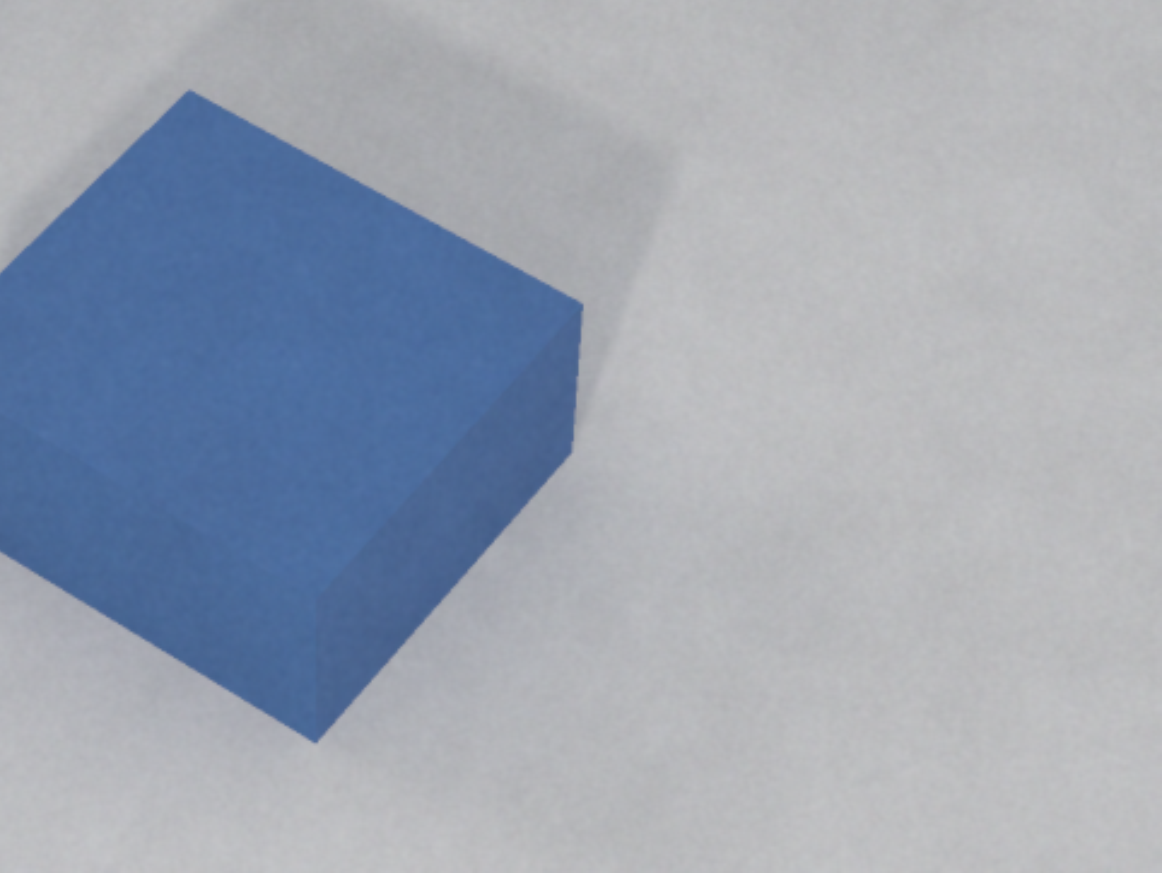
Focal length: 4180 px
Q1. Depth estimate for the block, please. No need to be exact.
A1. 50 centimeters

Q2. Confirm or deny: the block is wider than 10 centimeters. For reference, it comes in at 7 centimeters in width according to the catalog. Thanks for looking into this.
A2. no

